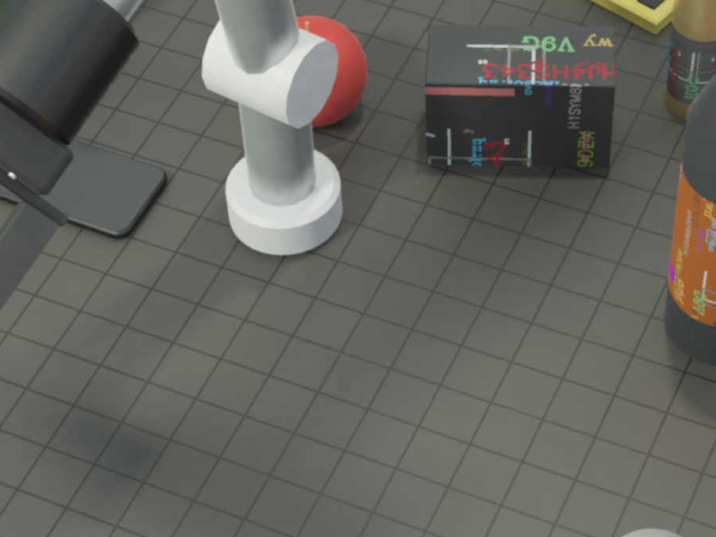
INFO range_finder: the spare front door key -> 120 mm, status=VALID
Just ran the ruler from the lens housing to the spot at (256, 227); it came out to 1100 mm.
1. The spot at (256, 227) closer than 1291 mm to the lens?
yes
